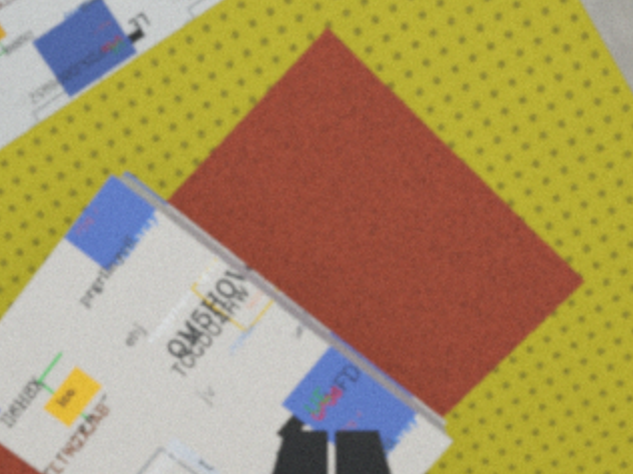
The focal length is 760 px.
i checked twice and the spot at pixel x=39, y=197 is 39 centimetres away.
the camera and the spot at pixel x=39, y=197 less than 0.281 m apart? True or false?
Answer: false
